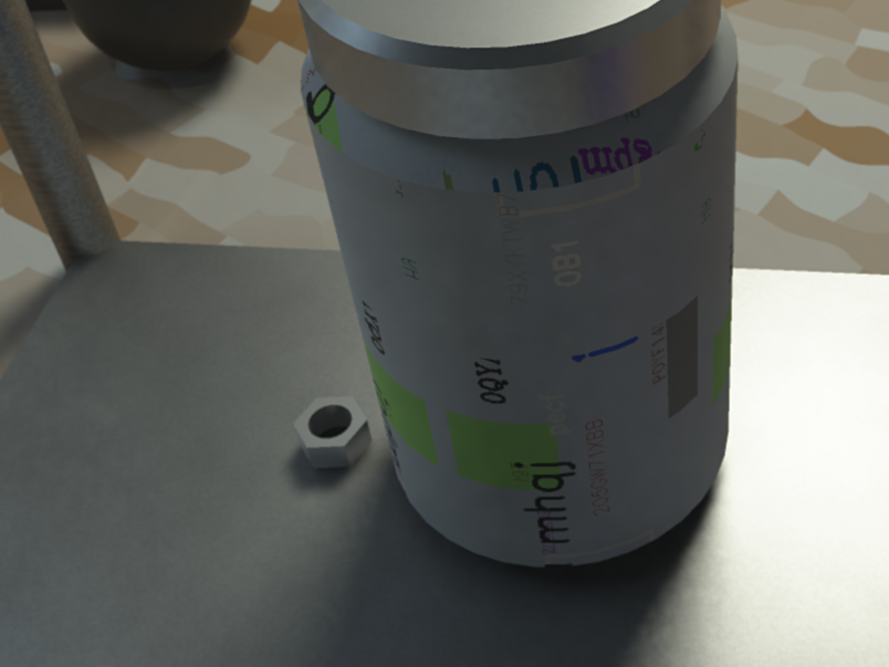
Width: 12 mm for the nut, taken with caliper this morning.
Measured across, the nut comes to 12 mm.
